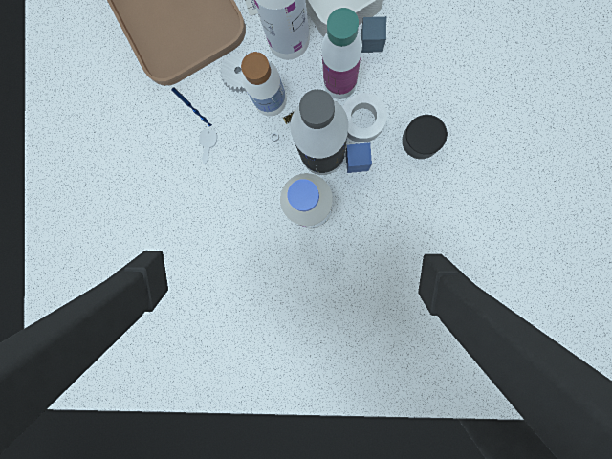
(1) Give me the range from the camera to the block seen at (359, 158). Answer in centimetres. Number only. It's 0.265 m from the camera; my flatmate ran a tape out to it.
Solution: 26.5
